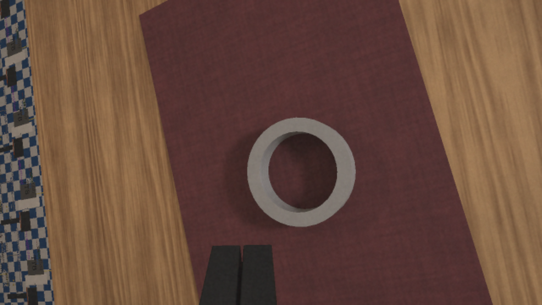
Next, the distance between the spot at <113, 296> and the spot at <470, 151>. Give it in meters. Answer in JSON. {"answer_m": 0.436}
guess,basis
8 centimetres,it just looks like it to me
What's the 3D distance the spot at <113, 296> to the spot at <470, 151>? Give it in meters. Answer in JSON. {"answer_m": 0.436}
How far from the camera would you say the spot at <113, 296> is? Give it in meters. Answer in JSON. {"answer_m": 0.427}
